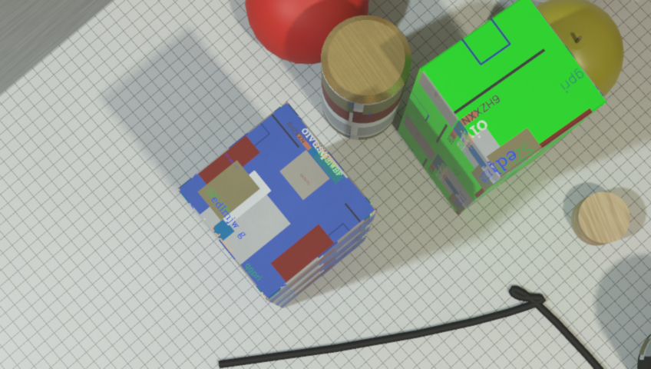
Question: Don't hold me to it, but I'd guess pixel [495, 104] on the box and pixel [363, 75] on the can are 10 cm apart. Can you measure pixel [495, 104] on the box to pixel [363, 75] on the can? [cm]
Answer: around 9 cm

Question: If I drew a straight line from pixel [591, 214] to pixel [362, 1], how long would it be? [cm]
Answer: around 21 cm

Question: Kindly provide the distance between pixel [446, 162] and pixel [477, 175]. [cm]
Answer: around 6 cm

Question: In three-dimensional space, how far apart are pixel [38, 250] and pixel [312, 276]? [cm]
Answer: around 21 cm

